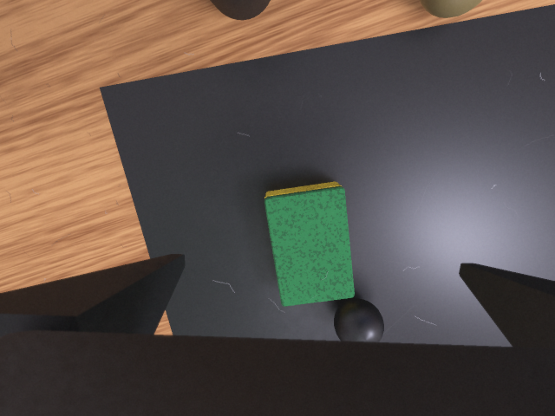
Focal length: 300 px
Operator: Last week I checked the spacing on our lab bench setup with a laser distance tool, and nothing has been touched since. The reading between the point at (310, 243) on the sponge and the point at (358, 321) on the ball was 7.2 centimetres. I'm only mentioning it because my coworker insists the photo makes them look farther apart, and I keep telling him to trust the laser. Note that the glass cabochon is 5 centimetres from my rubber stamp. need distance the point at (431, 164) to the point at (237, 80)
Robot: 16.1 centimetres
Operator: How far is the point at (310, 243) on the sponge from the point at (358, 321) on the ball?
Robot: 7.2 centimetres
